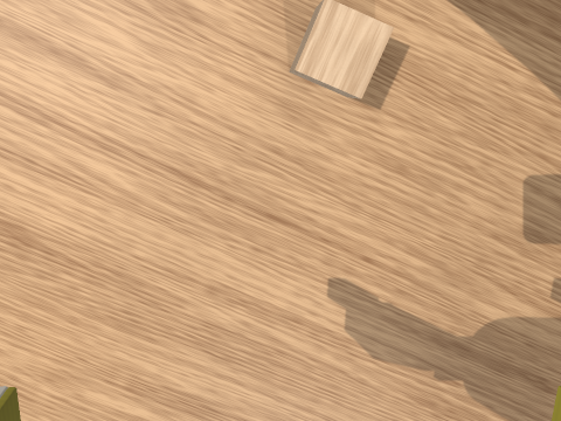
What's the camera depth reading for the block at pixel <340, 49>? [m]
Its depth is about 0.256 meters.
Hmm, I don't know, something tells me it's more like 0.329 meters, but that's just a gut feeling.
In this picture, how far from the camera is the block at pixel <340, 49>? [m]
Its depth is about 0.256 meters.
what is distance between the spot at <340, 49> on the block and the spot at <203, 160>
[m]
Estimated: 0.102 meters.
